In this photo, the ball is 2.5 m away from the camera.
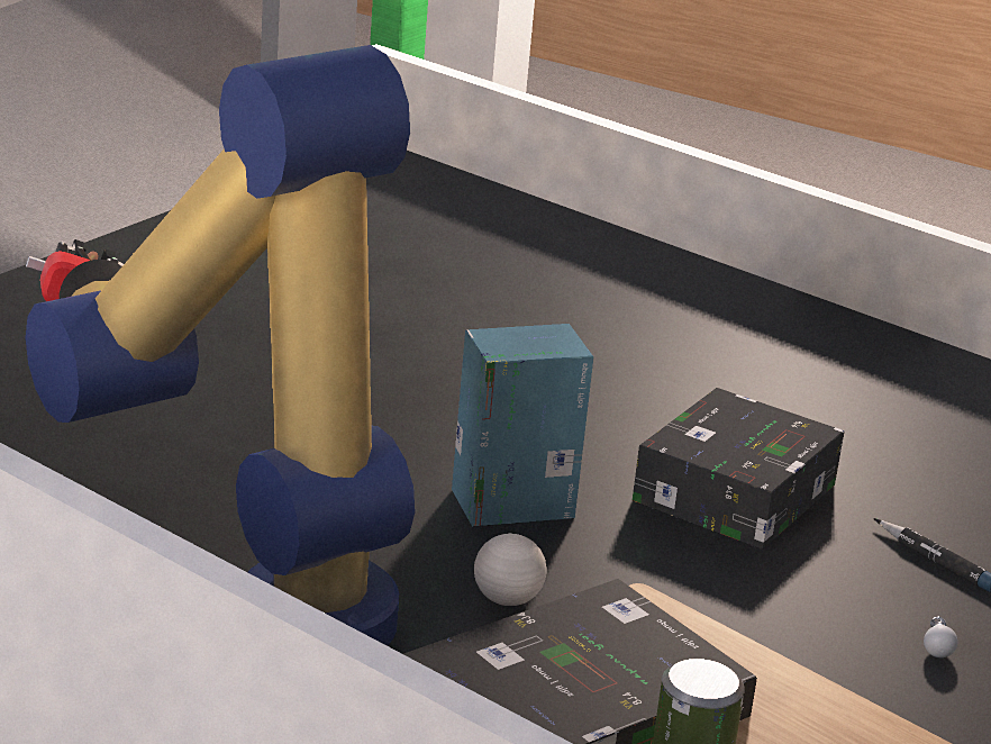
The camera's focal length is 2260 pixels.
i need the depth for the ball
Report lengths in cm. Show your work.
Depth = 250.0 cm (from the question)
So the depth is 250.0 cm.
